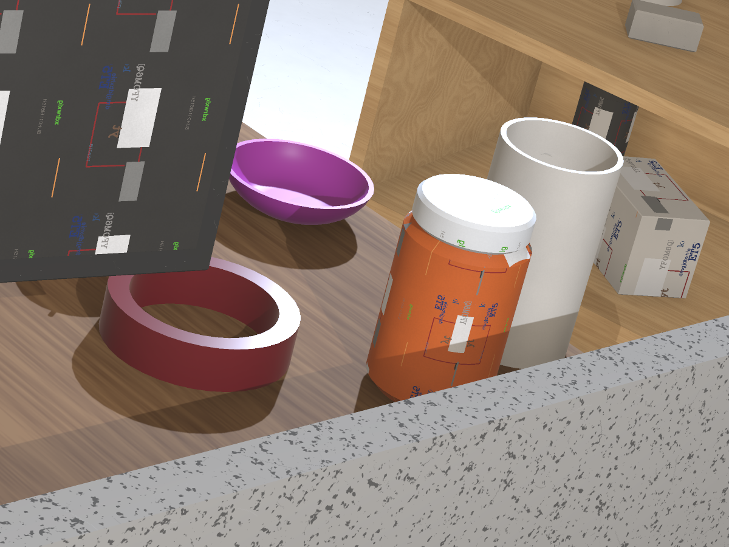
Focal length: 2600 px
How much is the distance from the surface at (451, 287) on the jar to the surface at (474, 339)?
As the crow flies, the surface at (451, 287) on the jar to the surface at (474, 339) is 0.031 meters.
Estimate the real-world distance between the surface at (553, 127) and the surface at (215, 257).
The 3D distance between the surface at (553, 127) and the surface at (215, 257) comes to 0.193 meters.
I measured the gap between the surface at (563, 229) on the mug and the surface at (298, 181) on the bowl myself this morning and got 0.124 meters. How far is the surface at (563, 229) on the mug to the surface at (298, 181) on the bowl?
The segment joining the surface at (563, 229) on the mug and the surface at (298, 181) on the bowl has a length of 0.124 meters.
